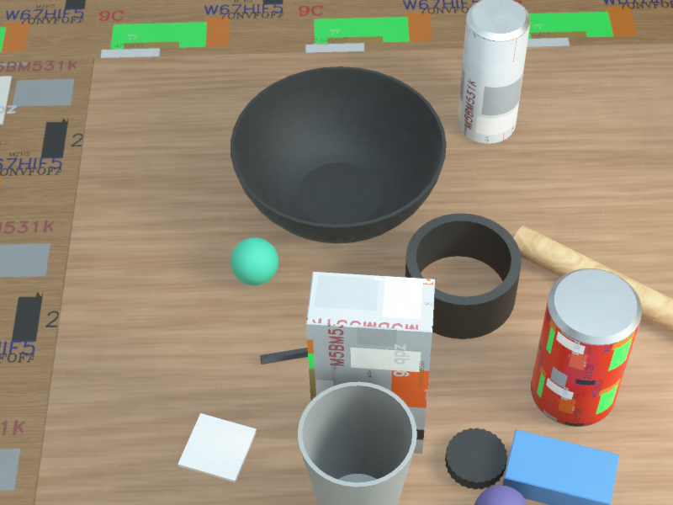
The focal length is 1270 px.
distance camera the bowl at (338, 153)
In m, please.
~1.142 metres
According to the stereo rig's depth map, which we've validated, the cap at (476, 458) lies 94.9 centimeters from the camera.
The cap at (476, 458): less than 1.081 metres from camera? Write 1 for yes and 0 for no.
1
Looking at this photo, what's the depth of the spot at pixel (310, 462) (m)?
~0.839 metres
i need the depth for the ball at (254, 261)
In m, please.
~1.033 metres
